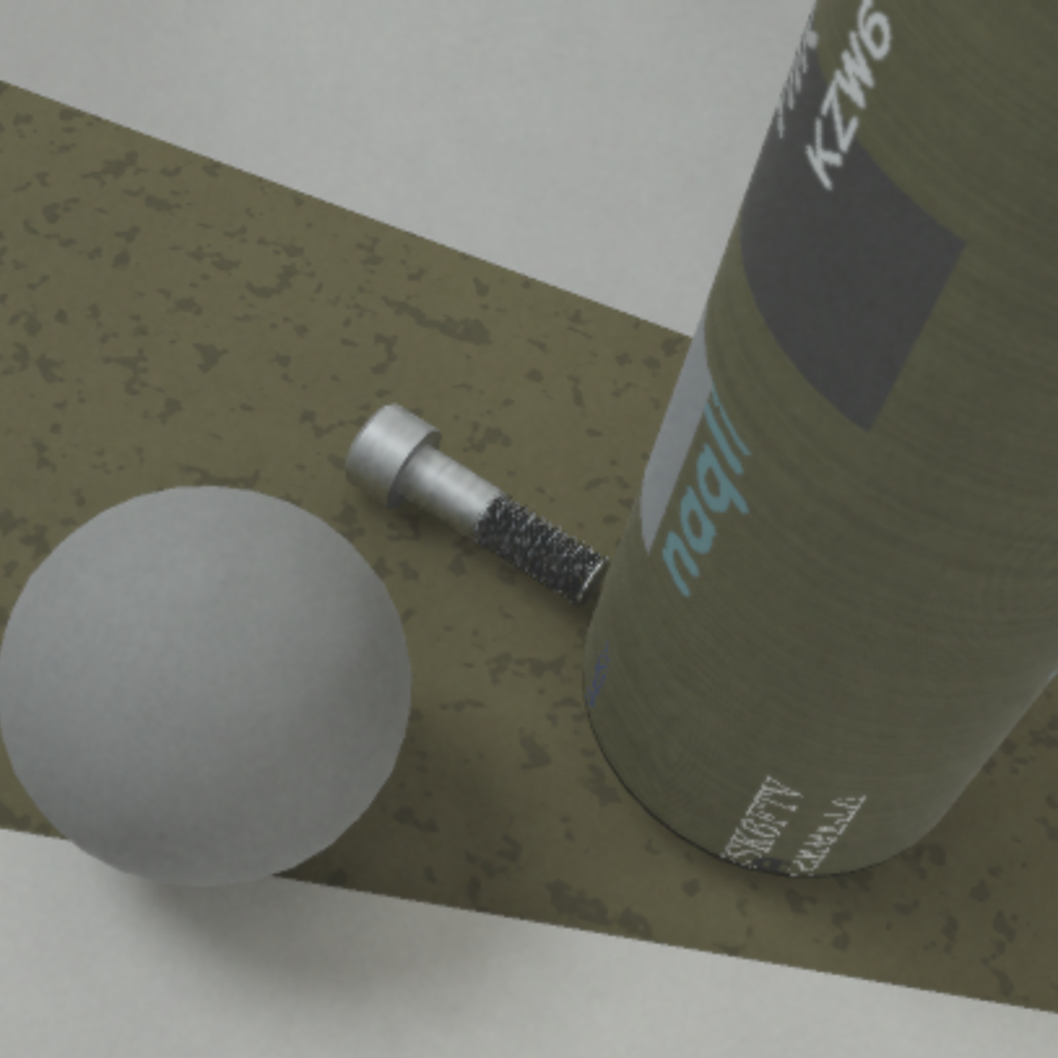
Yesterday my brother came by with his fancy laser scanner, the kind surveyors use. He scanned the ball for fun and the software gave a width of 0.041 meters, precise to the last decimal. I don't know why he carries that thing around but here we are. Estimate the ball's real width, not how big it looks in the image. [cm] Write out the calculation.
Actual size = 4.1 cm, as given
No estimate is needed, so the answer is 4.1 cm.
